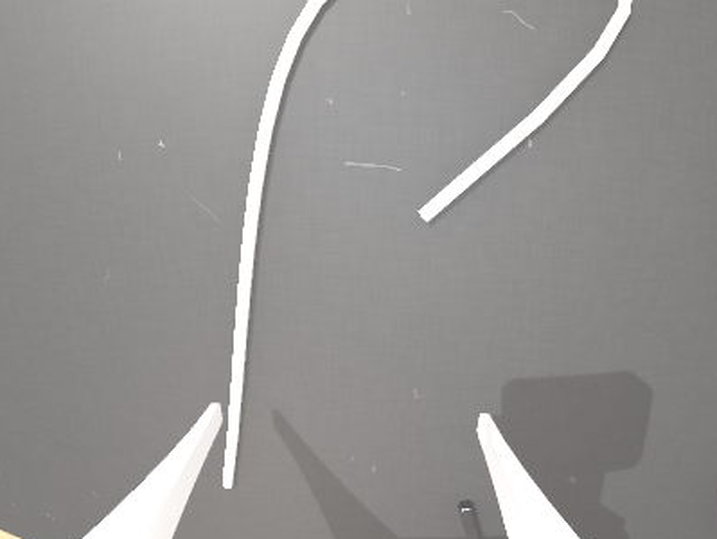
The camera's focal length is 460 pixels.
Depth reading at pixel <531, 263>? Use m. about 0.176 metres
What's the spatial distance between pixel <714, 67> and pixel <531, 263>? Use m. about 0.128 metres
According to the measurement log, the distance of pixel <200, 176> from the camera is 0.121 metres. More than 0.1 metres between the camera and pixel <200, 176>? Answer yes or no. yes
